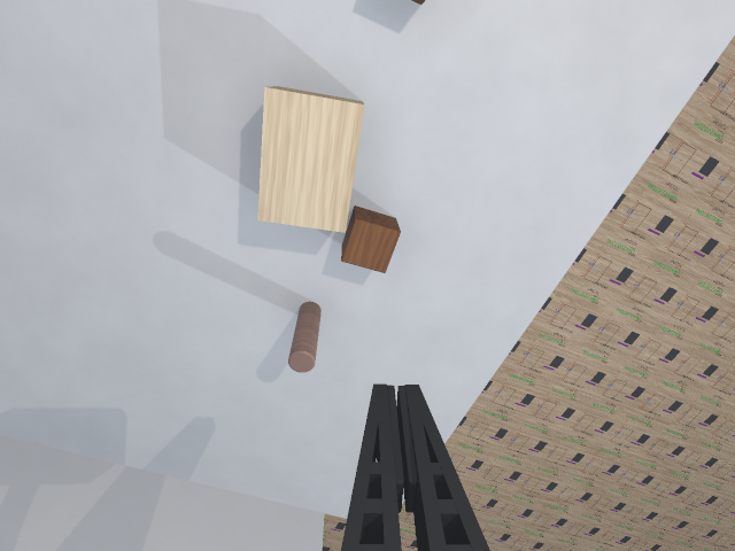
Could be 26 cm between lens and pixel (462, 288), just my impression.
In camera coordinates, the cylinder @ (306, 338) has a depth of 30 cm.
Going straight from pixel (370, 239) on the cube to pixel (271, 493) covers 33 cm.
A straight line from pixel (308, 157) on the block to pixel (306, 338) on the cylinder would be 13 cm long.
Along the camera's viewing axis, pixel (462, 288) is 35 cm out.
